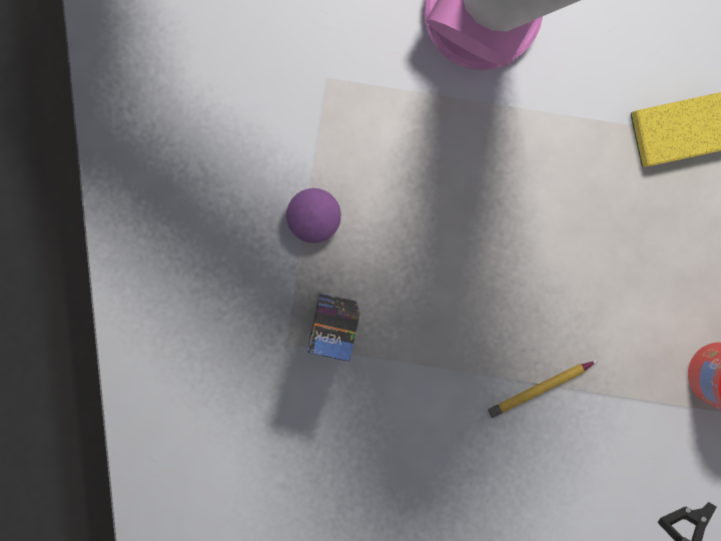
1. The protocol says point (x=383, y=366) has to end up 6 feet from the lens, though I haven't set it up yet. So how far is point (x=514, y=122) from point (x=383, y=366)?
1 foot
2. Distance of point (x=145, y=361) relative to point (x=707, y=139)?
2 feet
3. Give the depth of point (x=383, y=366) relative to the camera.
5 feet
